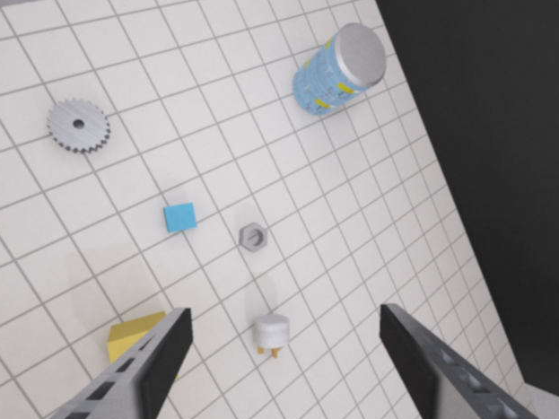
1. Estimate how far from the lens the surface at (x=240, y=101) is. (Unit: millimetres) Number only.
401
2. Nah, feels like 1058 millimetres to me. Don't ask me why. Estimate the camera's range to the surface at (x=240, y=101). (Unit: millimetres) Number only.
401
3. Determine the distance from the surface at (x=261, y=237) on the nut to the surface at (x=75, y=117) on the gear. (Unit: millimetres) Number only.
236
